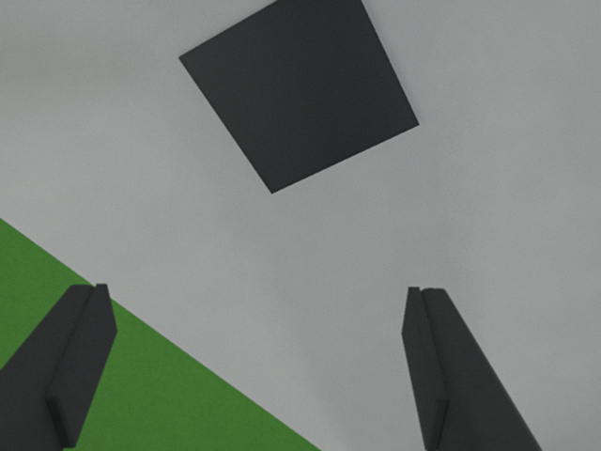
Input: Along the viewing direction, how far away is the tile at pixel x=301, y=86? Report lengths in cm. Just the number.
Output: 26
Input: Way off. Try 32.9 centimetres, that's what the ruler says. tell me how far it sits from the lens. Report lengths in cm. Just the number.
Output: 32.9
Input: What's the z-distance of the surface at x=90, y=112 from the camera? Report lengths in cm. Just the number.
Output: 34.1
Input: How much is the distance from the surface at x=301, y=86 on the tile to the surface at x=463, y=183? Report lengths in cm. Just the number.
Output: 12.2
